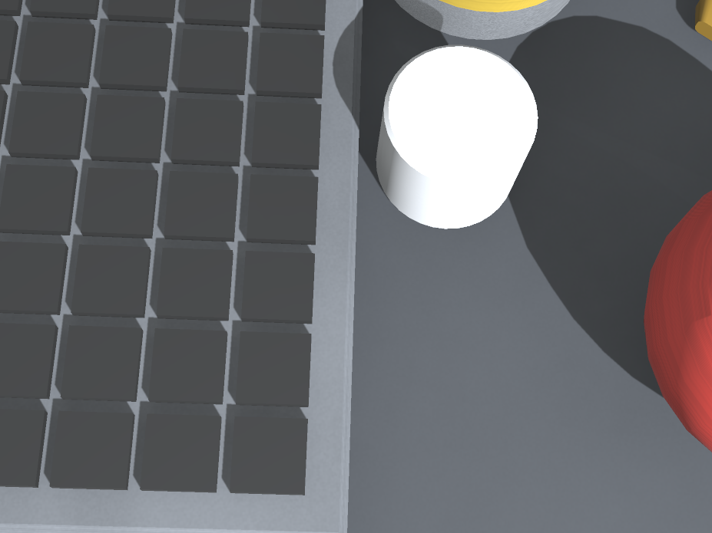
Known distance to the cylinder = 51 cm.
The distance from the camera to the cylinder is 51 cm.
